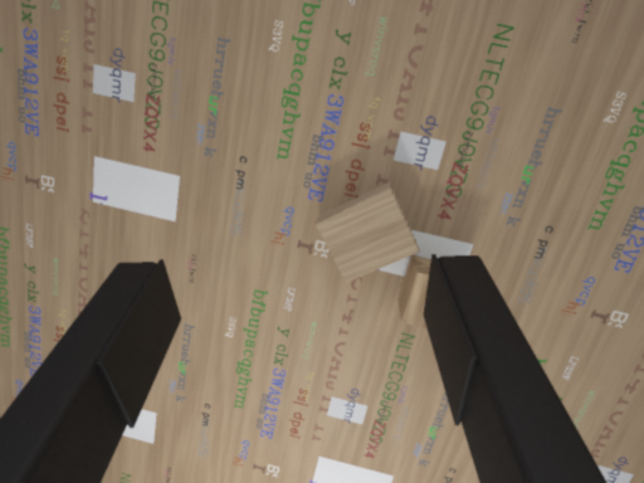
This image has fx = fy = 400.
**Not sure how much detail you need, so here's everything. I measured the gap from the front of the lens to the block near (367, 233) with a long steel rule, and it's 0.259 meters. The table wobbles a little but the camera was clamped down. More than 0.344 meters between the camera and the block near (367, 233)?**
no

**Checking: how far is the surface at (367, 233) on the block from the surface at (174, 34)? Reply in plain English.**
0.183 meters

